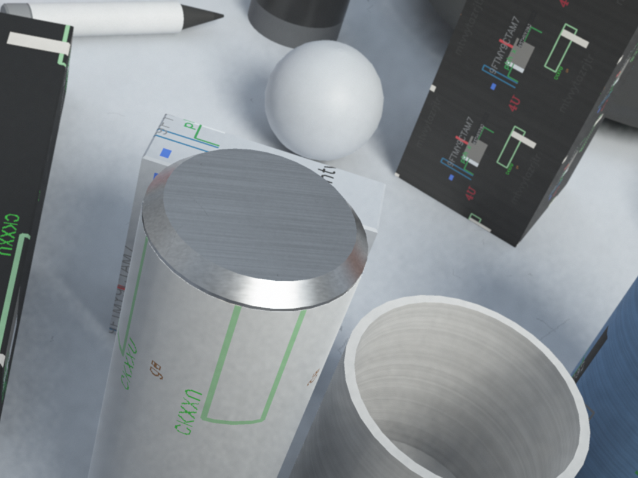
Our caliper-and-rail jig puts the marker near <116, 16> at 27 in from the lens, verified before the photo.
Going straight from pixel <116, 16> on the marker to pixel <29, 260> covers 10.5 in.
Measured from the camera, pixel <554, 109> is 22.9 in away.
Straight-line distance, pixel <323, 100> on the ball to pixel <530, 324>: 7.4 in.
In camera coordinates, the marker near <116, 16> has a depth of 27 in.
